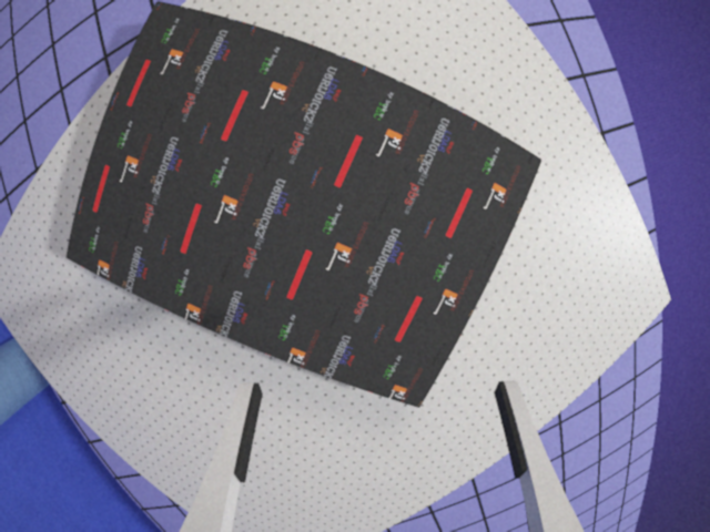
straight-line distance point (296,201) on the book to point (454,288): 9.2 cm
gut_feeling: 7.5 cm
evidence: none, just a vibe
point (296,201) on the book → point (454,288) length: 9.2 cm
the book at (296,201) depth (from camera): 17.5 cm
